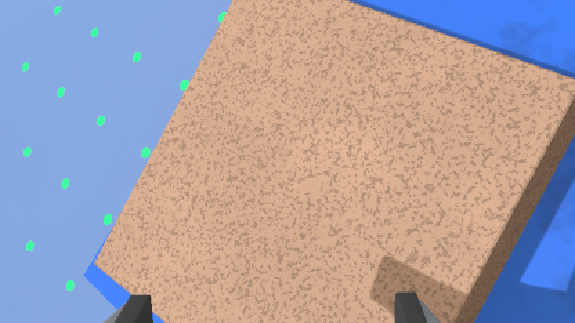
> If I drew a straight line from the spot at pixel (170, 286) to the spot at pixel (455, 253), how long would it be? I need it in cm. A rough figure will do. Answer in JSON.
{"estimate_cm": 14}
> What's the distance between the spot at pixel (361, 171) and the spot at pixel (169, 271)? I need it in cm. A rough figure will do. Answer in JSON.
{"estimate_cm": 11}
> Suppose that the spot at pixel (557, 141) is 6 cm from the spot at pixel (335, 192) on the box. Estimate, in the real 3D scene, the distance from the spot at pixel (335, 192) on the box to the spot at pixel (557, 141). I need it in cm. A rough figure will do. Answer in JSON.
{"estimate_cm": 6}
